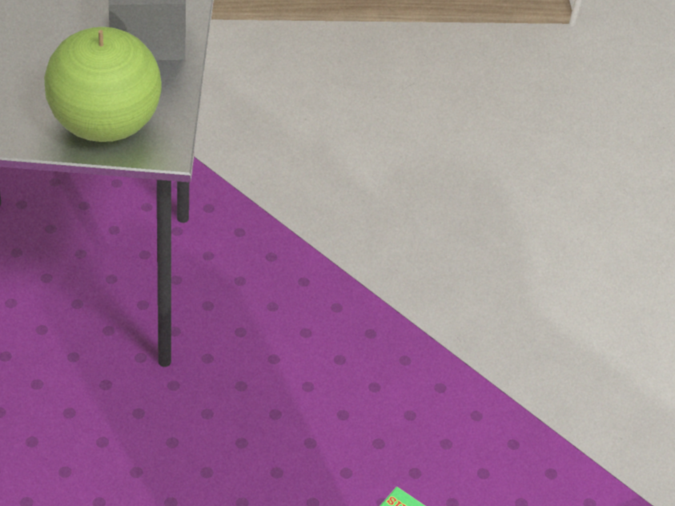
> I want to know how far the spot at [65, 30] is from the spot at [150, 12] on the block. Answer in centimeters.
~7 cm.
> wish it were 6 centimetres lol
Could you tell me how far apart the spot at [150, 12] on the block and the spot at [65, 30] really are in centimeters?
~7 cm.
